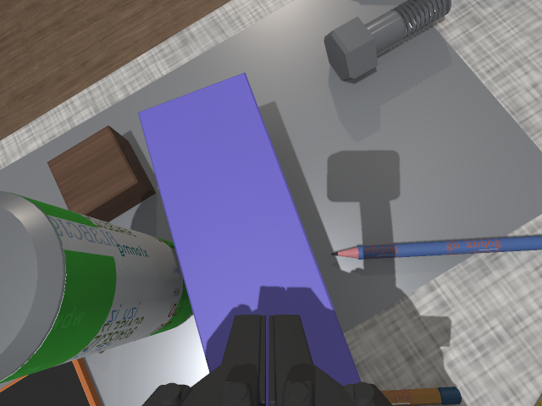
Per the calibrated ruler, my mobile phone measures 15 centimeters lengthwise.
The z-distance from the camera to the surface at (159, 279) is 15 centimeters.
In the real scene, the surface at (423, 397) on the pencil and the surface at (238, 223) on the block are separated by 14 centimeters, point to point.
